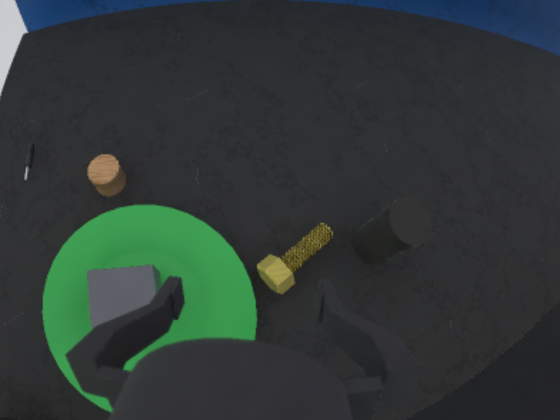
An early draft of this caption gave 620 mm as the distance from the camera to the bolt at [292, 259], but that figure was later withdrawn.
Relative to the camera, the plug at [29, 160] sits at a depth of 276 mm.
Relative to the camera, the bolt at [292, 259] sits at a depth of 287 mm.
